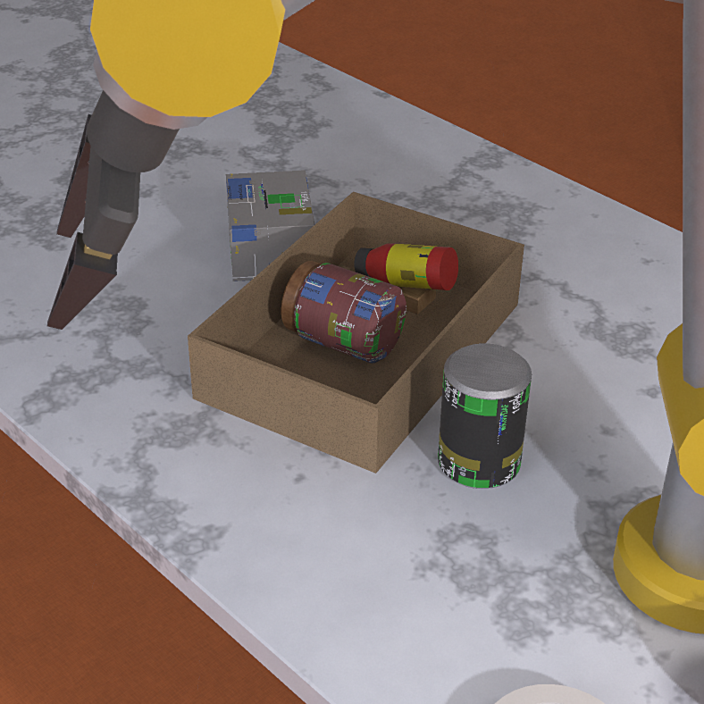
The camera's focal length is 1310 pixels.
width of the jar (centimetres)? The width of the jar is 7.5cm.
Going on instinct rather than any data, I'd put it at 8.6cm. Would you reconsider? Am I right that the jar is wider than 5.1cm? Yes.
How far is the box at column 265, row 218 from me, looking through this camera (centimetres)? Seen from the camera, the box at column 265, row 218 lies at a depth of 137.1cm.
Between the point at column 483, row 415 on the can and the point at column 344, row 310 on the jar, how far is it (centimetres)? The 3D distance between the point at column 344, row 310 on the jar and the point at column 483, row 415 on the can comes to 21.1cm.
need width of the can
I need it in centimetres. The can has a width of 7.2cm.
